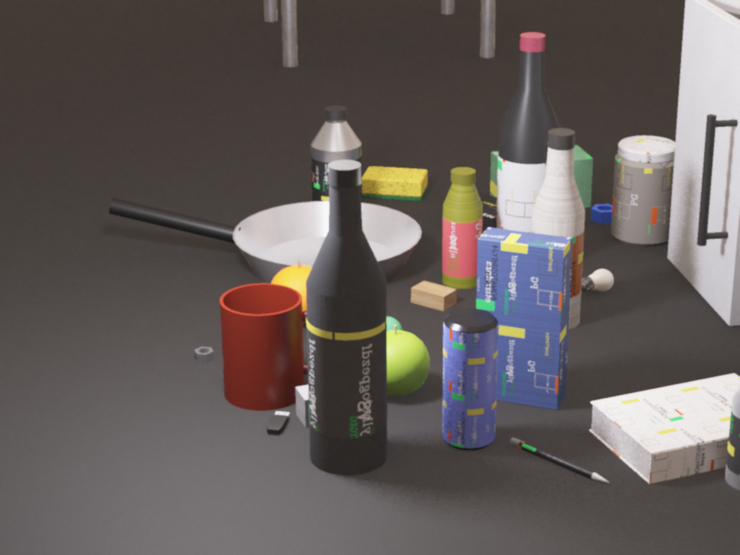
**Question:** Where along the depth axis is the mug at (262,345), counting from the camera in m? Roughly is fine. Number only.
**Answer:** 1.6

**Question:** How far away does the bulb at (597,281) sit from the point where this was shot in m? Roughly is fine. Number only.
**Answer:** 1.9

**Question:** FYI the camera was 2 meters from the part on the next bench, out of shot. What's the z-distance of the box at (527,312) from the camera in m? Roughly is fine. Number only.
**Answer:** 1.6

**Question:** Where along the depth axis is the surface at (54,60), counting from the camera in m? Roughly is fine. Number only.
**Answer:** 3

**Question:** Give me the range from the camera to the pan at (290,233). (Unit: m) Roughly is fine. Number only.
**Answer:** 2.1

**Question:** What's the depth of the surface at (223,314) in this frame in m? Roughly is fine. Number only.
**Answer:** 1.6

